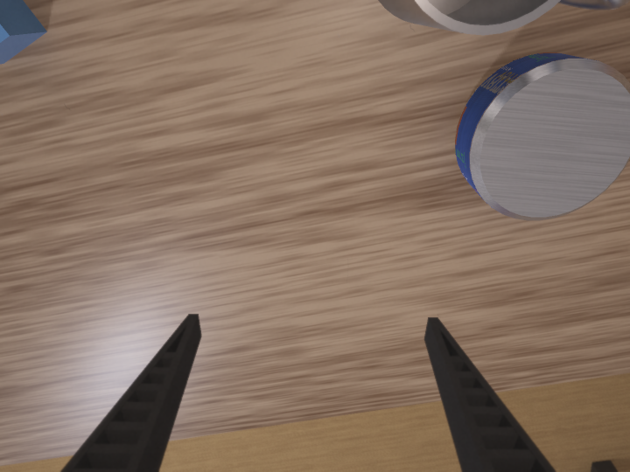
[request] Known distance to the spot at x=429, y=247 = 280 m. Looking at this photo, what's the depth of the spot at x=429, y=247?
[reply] 280 m can't be right. It looks like about 285 mm.
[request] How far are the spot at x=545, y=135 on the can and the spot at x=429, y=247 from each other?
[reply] approximately 100 mm
